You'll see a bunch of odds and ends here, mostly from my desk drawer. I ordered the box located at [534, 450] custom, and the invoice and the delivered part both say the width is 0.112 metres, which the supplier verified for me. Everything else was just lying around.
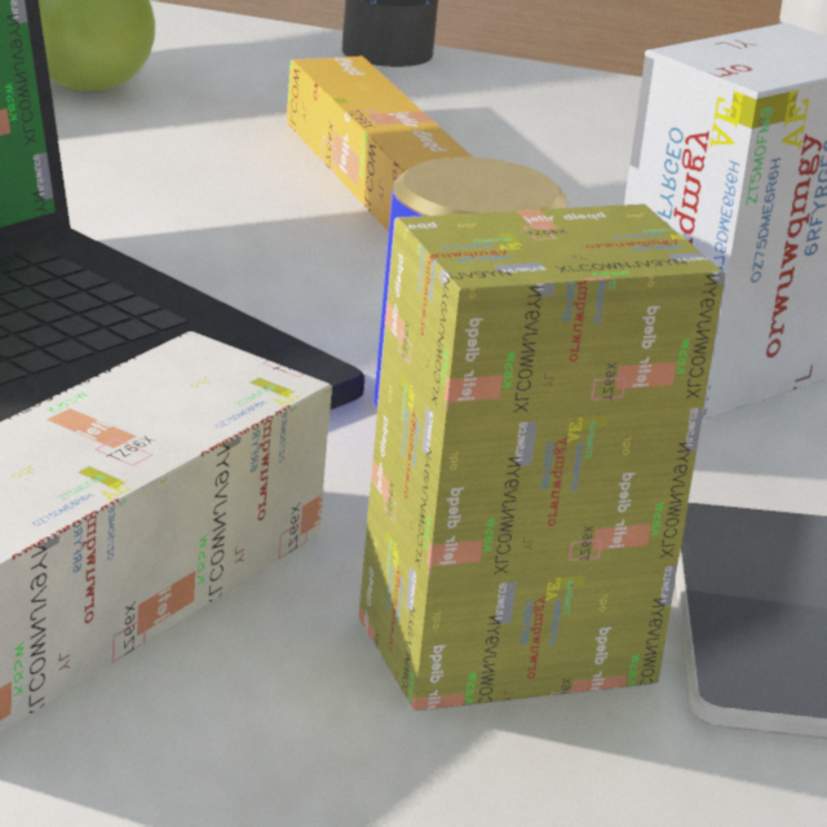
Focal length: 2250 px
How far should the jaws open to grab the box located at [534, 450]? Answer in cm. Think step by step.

Physical size ≈ 11.2 cm (from the question)
So the width is 11.2 cm.
